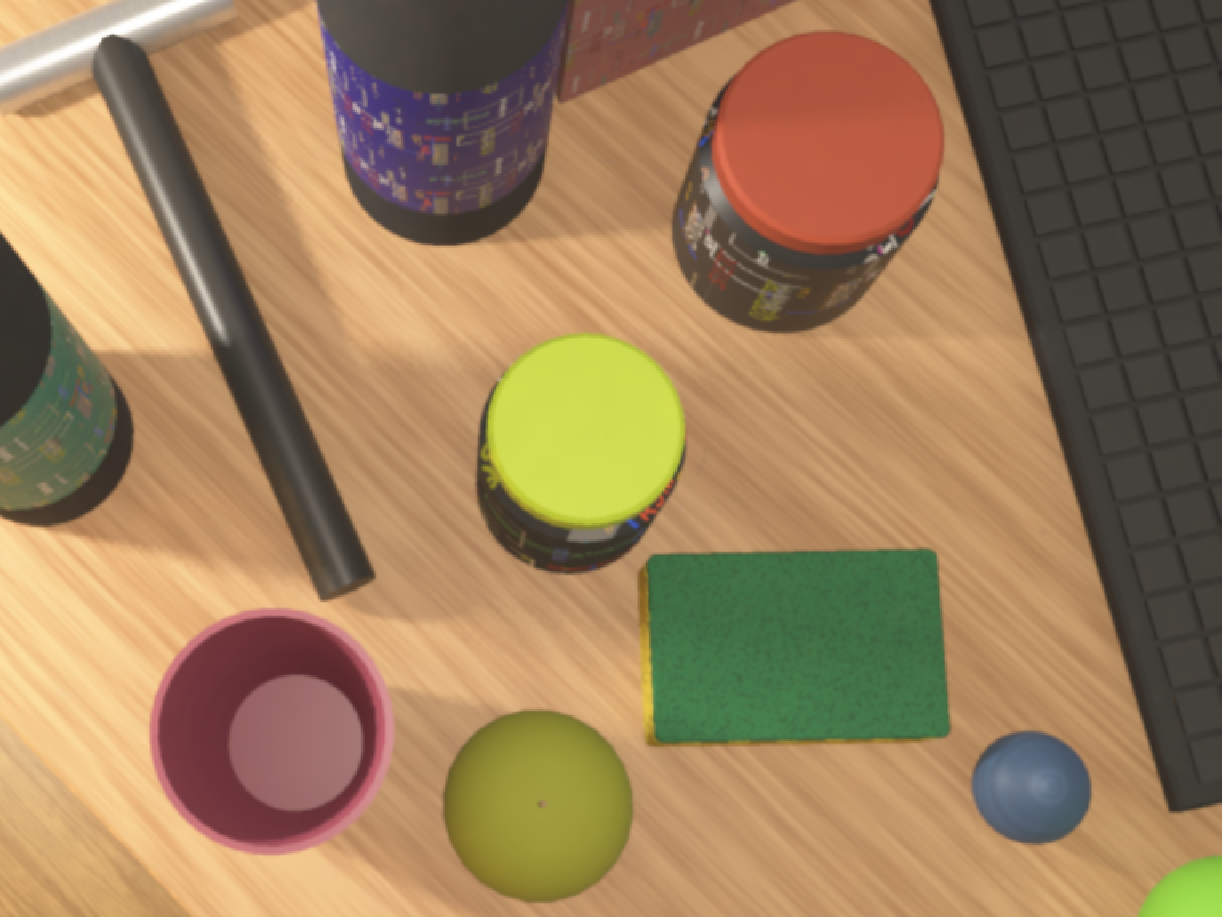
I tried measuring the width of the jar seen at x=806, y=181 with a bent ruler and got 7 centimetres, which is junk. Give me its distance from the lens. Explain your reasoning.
Real span ≈ 8.7 cm
Endpoints: (710, 108), (896, 252)
Apparent span = √((896 - 710)² + (252 - 108)²) = 235 px
Focal length ≈ 1710 px
Depth = focal length · real span / apparent span = 1710 · 8.7 / 235 = 63.3 cm
